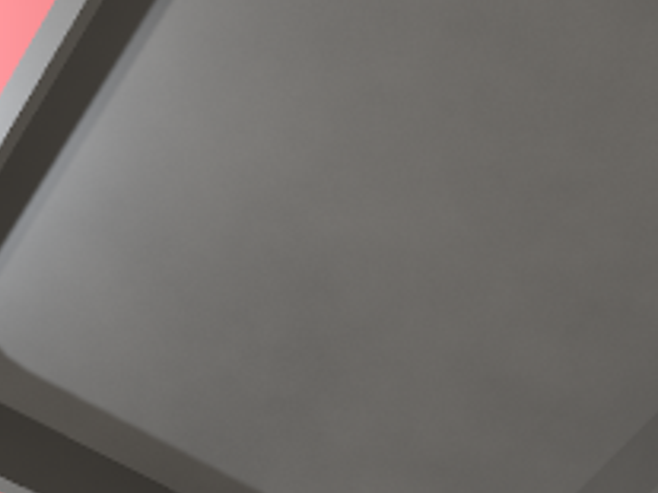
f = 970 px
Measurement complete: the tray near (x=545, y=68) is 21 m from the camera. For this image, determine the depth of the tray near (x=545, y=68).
It looks closer to 0.21 m, so I'd double-check that 21 m.
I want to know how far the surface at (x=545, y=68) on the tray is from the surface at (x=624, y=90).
0.02 m
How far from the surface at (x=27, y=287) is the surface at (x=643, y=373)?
0.15 m
